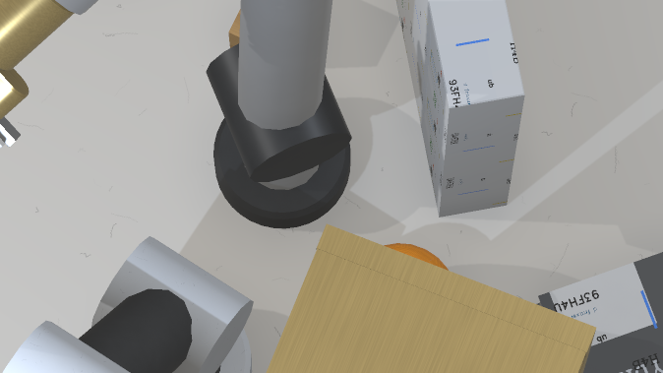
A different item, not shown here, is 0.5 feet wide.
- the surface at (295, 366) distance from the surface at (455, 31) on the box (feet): 1
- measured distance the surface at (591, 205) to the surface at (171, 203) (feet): 1
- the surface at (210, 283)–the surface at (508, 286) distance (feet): 1
